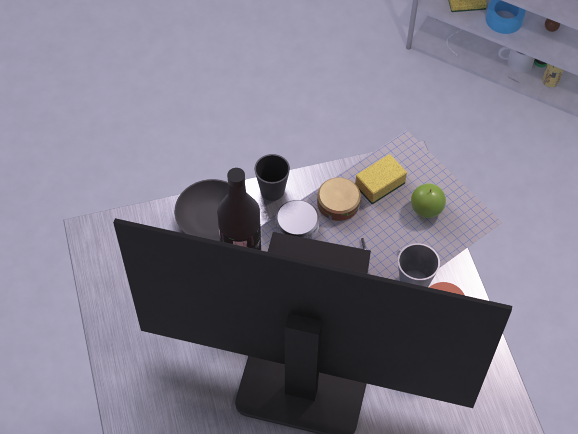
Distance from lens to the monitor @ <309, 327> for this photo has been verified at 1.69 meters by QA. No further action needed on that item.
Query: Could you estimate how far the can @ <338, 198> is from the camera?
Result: ~2.11 meters.
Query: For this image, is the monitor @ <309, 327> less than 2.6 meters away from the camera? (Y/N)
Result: Y.
